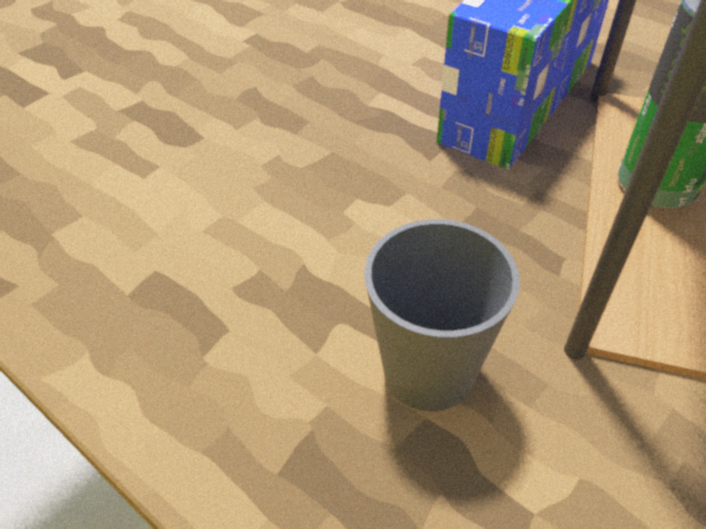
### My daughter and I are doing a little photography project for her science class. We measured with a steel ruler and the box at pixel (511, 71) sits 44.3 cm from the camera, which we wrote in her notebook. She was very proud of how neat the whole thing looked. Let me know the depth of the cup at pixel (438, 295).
37.5 cm

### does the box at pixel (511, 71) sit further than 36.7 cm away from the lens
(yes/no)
yes

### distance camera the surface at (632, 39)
61.9 cm

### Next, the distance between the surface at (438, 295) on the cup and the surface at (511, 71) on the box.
17.1 cm

